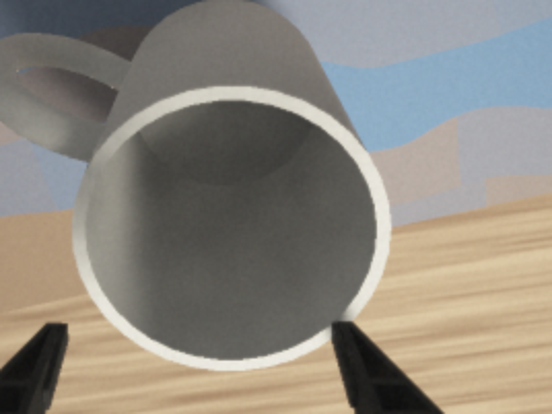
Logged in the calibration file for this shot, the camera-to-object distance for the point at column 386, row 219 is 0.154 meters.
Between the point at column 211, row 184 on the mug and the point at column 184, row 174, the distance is 0.01 meters.
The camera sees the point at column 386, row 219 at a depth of 0.154 meters.
